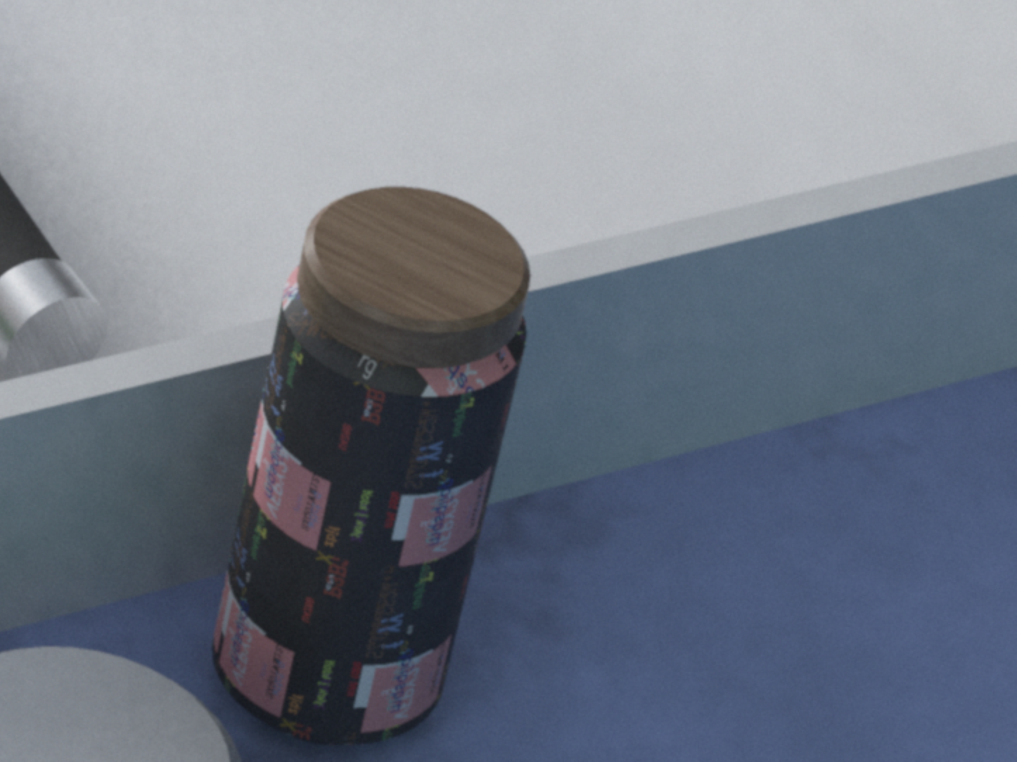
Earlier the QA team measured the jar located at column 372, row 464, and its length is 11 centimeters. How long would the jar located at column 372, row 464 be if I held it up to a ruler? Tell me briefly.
It's 11 centimeters long.
